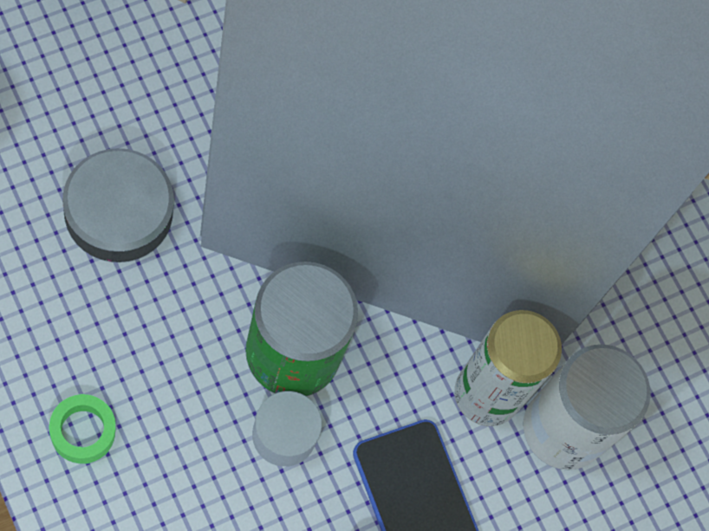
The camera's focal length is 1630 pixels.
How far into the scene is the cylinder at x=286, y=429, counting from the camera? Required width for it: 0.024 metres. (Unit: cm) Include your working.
Real size: about 4.8 cm
Edge pixels: (256, 418), (317, 439)
Size in pixels = sqrt((317 - 256)^2 + (439 - 418)^2) = 65 px
Depth = focal length * real size / size in pixels = 1630 * 4.8 / 65 = 120.4 cm
